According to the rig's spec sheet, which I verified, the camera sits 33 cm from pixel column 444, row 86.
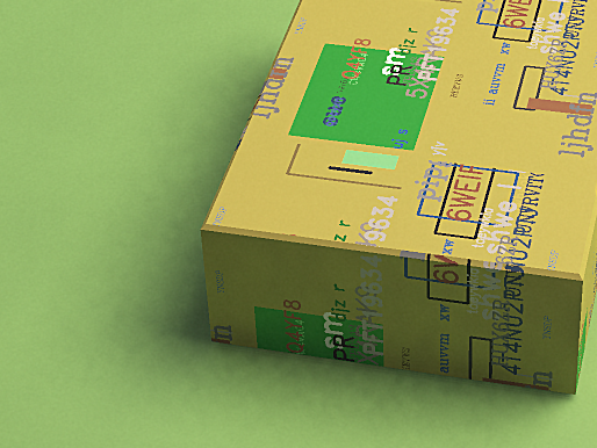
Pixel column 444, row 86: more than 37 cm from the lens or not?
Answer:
No.
